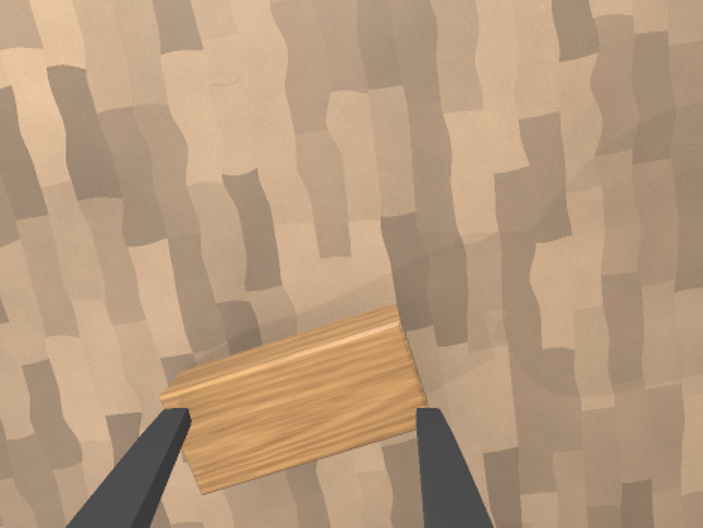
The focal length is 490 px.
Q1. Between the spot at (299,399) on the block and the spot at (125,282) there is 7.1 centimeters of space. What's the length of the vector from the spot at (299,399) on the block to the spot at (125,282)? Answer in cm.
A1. The stated value is 7.1 centimeters.

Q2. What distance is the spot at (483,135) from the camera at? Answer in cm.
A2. 15.5 centimeters from the camera.

